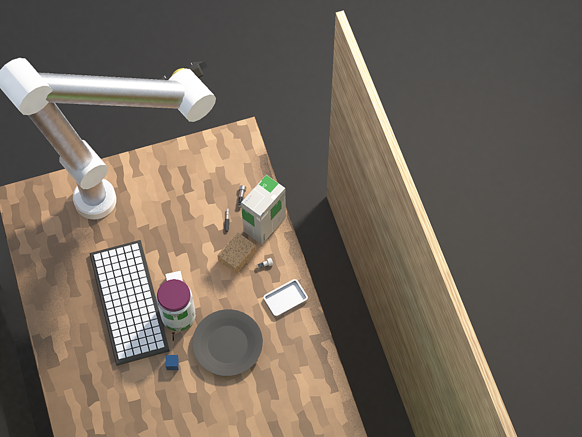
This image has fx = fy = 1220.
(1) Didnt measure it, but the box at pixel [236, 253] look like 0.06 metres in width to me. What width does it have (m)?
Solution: 0.09 metres.
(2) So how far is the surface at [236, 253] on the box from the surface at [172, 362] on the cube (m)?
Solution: 0.32 metres.
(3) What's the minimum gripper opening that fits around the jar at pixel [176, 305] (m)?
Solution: 0.08 metres.
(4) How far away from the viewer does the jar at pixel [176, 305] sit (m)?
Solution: 2.83 metres.
